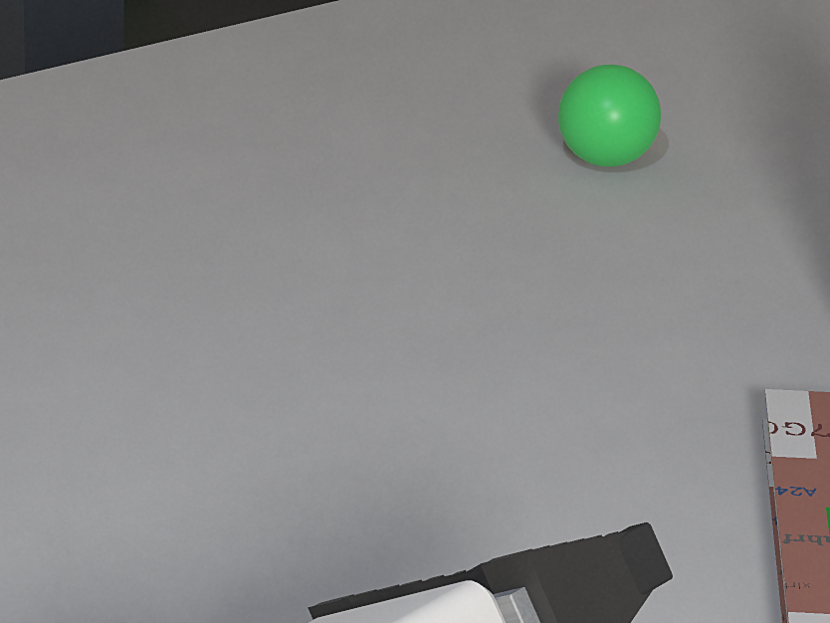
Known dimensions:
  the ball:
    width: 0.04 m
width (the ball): 0.04 m
